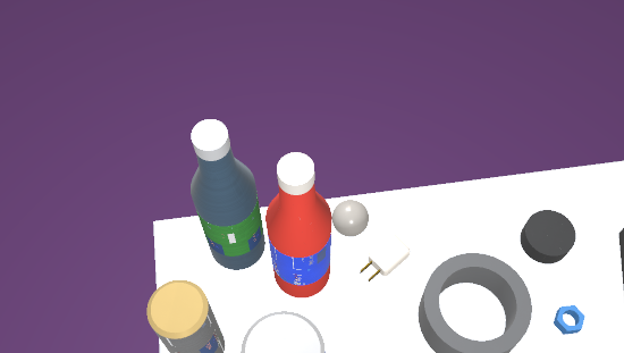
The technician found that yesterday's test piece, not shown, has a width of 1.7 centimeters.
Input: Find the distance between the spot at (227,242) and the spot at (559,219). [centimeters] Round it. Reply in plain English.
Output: Between the spot at (227,242) and the spot at (559,219), the distance is 36 centimeters.
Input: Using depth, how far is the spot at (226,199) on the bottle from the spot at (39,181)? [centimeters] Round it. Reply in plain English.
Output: Between the spot at (226,199) on the bottle and the spot at (39,181), the distance is 130 centimeters.
